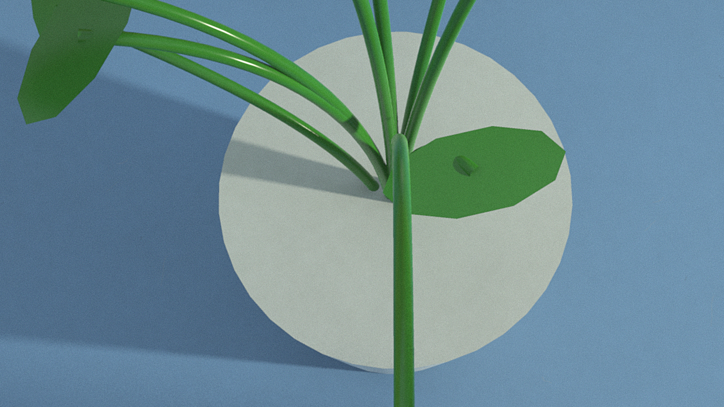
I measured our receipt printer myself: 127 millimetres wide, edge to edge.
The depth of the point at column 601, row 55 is 639 millimetres.
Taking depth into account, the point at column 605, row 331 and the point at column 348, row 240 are 151 millimetres apart.
